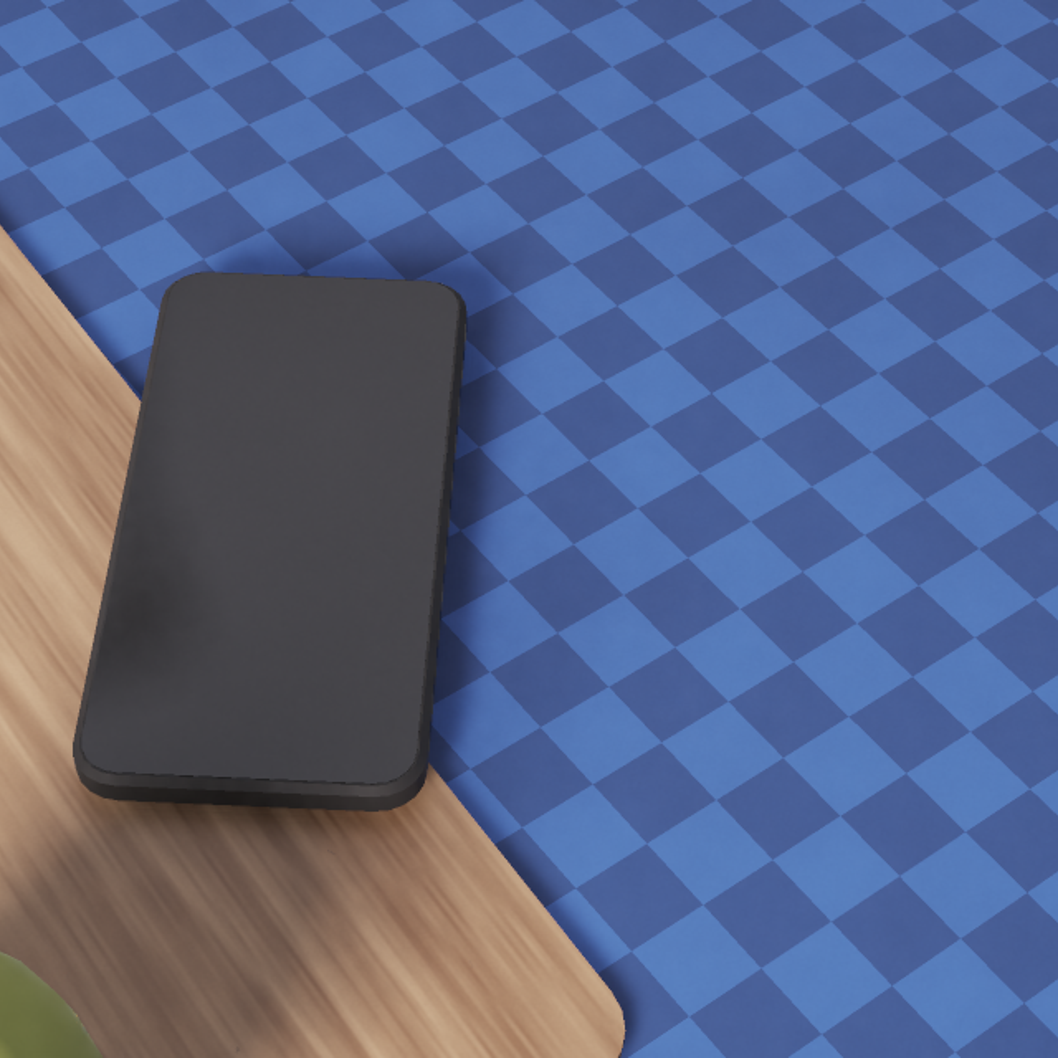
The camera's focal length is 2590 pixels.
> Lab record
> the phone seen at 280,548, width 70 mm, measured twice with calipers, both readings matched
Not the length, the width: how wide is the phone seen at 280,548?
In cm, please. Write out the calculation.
Real size ~ 7.0 cm, as given
No estimate is needed, so the answer is 7.0 cm.
